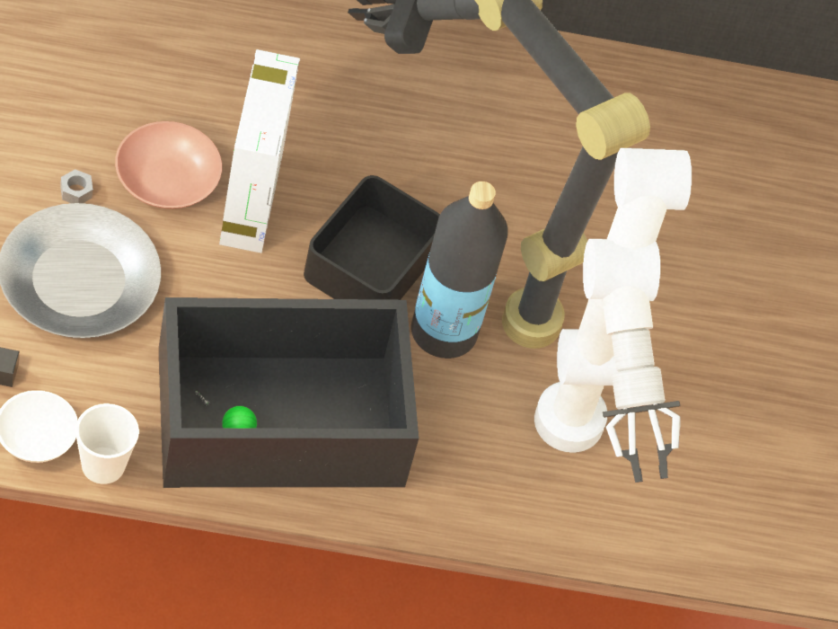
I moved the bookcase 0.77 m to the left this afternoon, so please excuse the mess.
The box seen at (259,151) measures 0.06 m across.
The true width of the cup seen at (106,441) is 0.07 m.
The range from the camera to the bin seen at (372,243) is 3.87 m.
